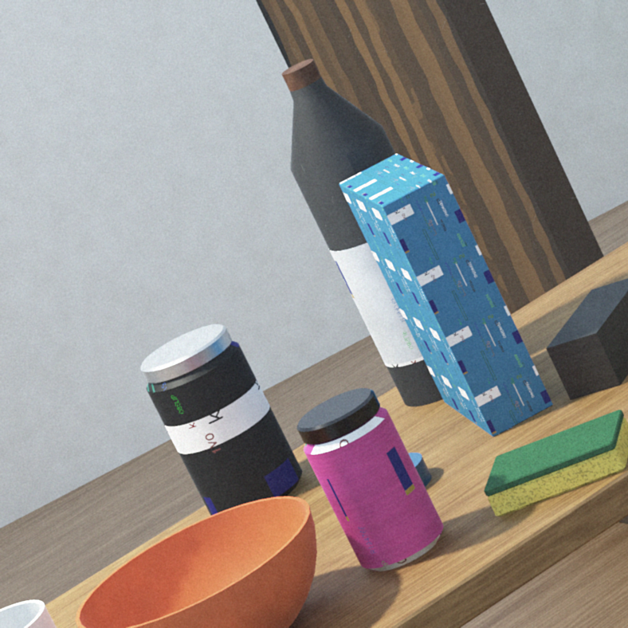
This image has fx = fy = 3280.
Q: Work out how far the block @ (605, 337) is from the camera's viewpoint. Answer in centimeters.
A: 267 cm
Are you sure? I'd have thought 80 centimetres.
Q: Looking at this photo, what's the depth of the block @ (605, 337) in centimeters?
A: 267 cm
